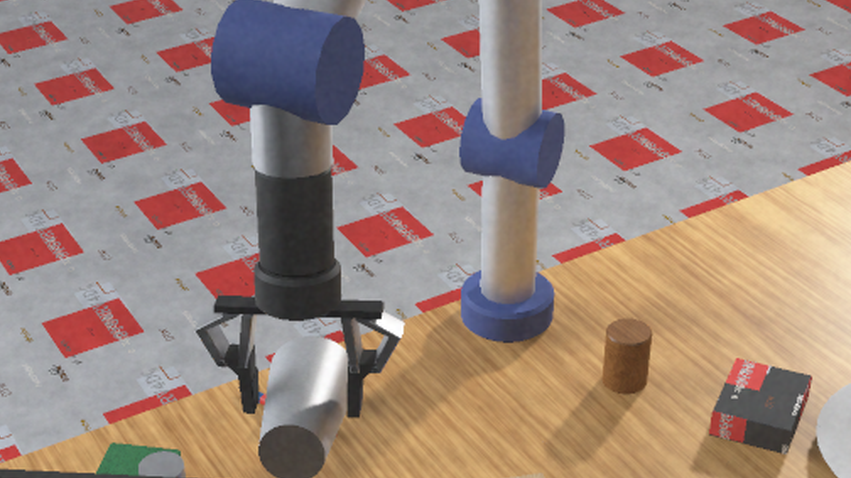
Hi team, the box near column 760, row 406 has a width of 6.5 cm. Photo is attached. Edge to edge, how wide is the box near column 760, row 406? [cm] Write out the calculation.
Real size ≈ 6.5 cm (from the question)
No estimate is needed, so the answer is 6.5 cm.
